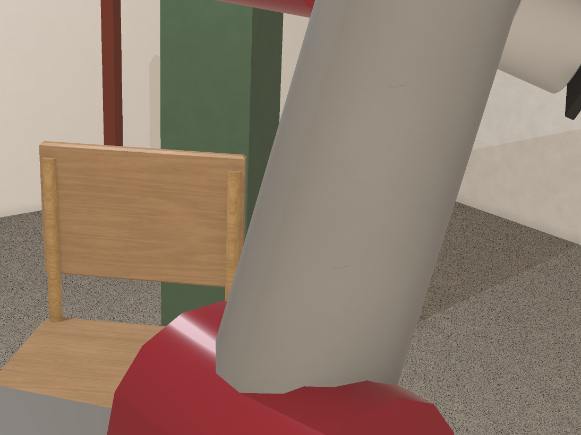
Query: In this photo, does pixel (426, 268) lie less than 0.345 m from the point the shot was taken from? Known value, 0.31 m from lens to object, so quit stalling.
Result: Yes
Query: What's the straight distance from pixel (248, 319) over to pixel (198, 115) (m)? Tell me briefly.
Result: It comes to 1.892 m.
